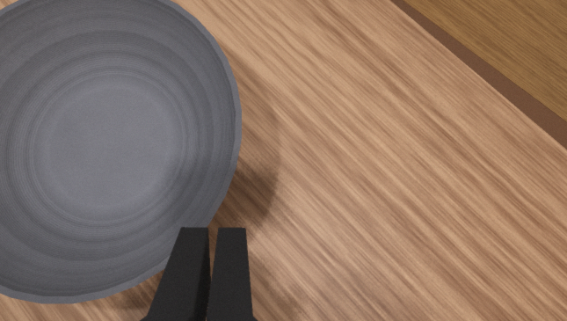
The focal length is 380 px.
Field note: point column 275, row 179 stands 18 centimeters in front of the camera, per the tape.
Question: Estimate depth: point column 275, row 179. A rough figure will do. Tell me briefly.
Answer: The camera is 18 centimeters from point column 275, row 179.

